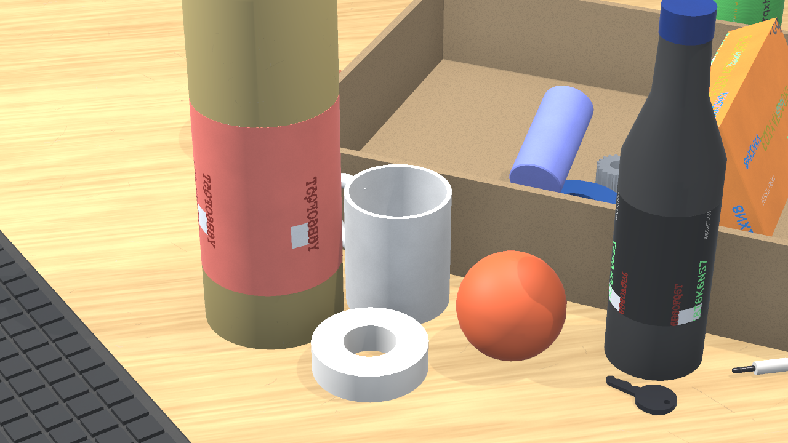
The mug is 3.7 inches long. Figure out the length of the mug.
3.7 inches
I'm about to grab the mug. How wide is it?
2.6 inches
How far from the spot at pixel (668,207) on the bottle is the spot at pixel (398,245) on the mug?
6.7 inches
